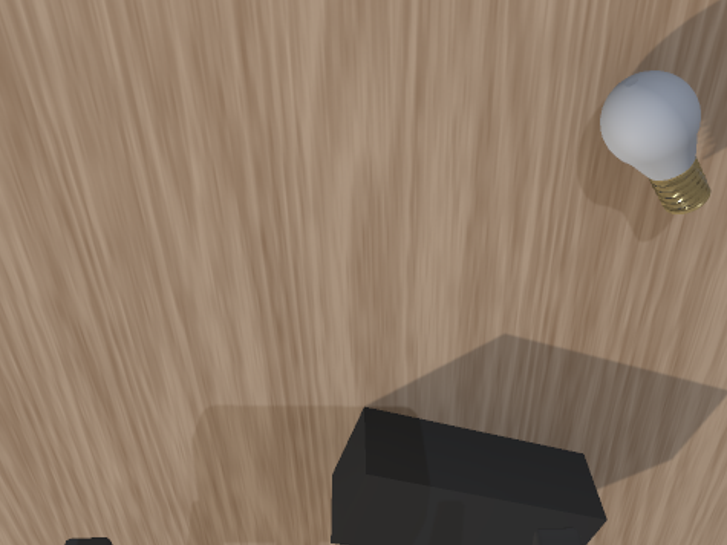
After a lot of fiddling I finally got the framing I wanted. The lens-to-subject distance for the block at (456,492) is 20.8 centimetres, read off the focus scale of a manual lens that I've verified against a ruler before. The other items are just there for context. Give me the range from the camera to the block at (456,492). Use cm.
20.8 centimetres
